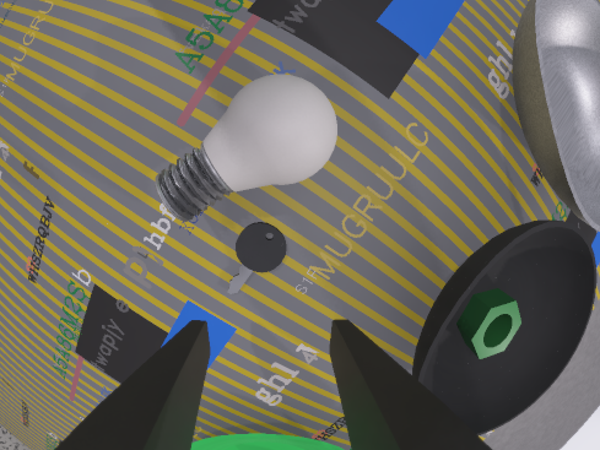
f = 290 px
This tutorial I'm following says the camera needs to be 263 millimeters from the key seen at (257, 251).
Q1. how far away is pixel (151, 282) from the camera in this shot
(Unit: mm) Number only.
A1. 150

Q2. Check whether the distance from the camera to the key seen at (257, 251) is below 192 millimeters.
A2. yes

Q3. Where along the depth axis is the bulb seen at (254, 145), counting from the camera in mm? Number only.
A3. 97

